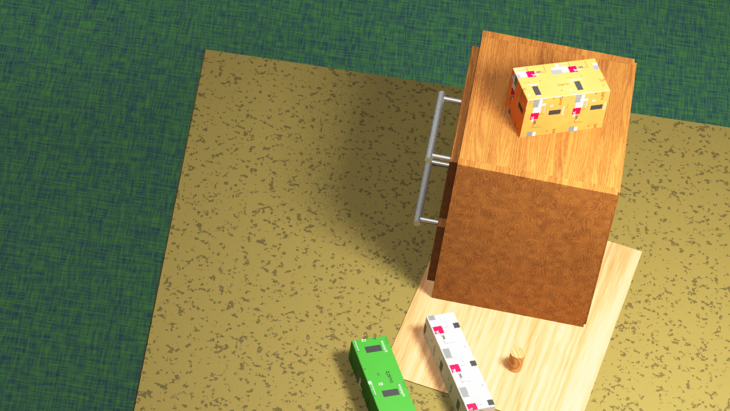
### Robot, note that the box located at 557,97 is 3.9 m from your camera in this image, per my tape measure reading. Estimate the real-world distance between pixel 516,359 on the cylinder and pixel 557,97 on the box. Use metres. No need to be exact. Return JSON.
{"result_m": 0.4}

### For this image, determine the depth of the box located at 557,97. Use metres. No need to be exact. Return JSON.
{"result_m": 3.9}

